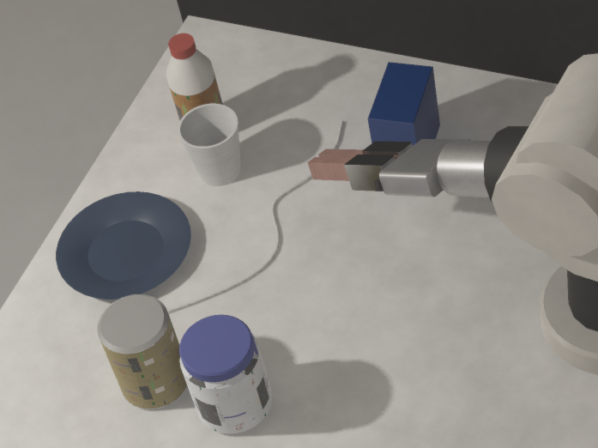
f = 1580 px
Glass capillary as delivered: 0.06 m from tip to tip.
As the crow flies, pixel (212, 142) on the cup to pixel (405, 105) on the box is 0.25 m.
